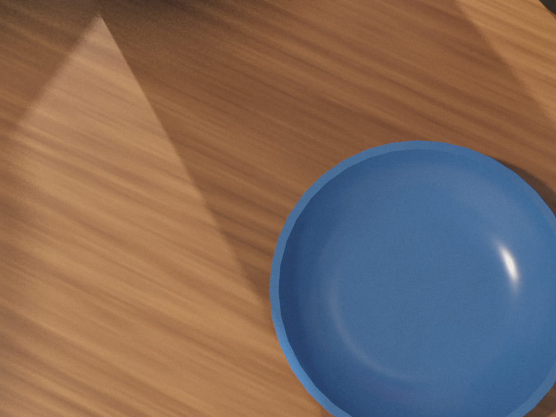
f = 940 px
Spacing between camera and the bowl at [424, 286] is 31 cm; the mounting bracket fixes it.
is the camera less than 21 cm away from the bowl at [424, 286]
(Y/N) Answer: N.
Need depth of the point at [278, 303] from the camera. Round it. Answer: 29 cm.
